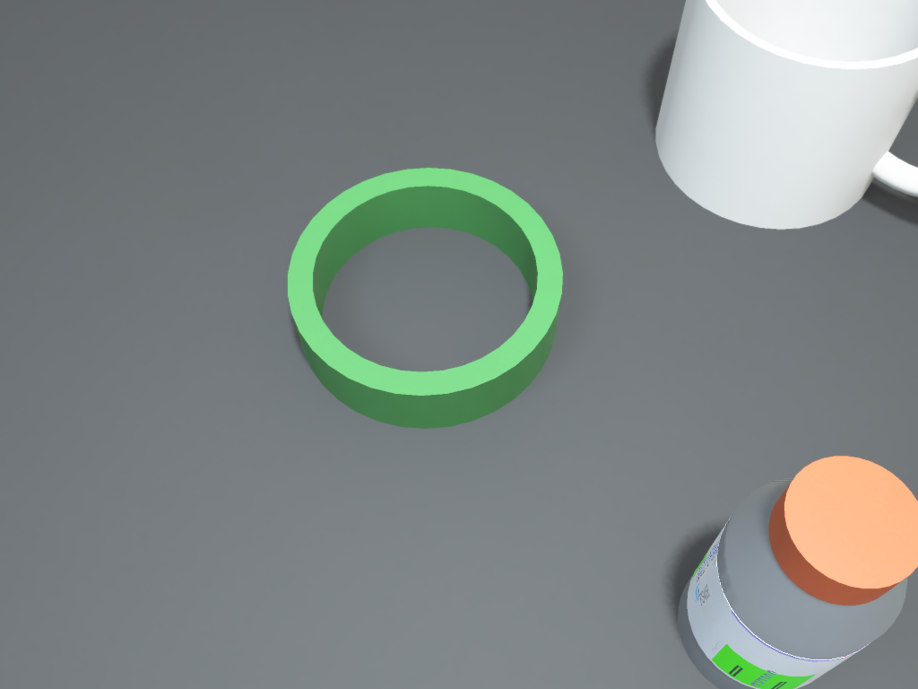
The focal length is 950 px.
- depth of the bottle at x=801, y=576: 0.206 m
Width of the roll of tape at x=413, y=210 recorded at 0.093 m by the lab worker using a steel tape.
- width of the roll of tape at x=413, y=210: 0.093 m
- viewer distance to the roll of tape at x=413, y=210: 0.36 m
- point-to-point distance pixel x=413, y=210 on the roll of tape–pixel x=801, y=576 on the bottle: 0.204 m
